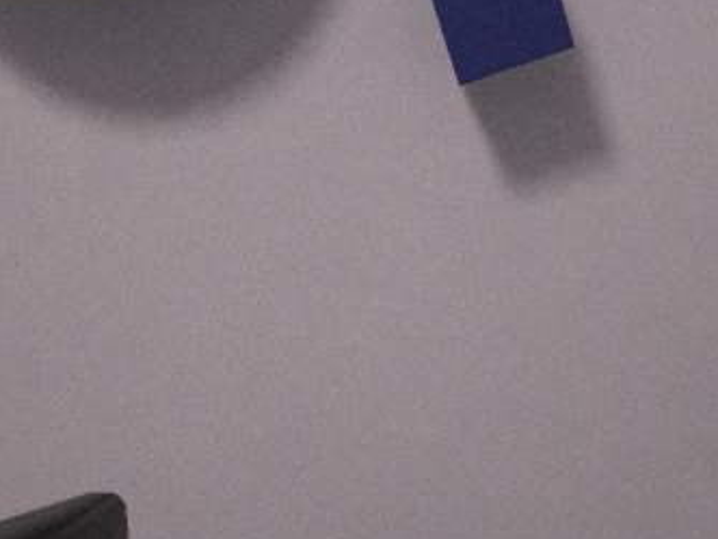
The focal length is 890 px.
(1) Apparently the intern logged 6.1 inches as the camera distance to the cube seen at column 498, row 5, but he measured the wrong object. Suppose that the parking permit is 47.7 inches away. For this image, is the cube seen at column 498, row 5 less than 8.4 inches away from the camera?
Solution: no
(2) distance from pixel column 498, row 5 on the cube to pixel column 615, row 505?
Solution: 9.8 inches
